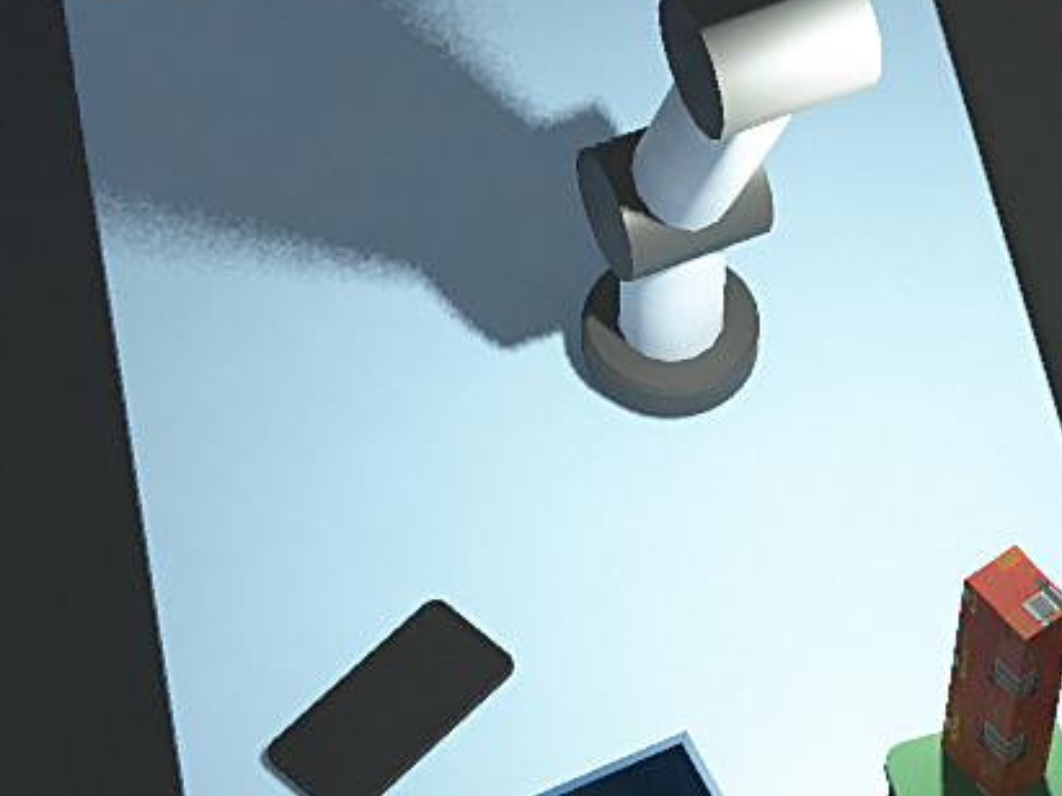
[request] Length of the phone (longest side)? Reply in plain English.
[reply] The longest visible dimension of the phone is 0.16 meters.
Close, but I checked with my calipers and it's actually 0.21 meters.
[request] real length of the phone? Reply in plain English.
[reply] The true length of the phone, not its pixel size, is 0.21 meters.
